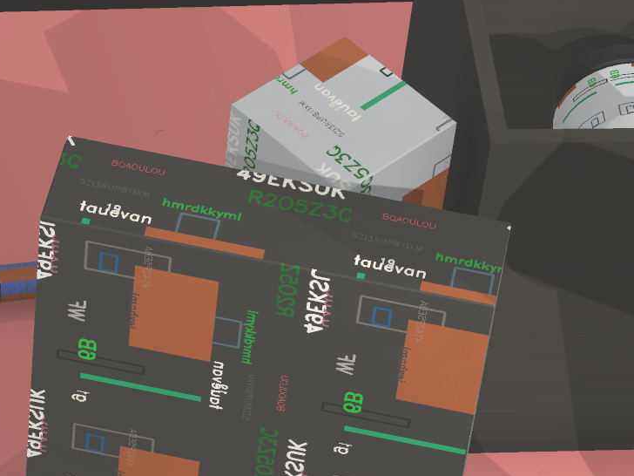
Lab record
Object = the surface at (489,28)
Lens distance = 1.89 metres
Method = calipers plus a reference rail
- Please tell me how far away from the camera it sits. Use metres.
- The stated value is 1.89 metres.
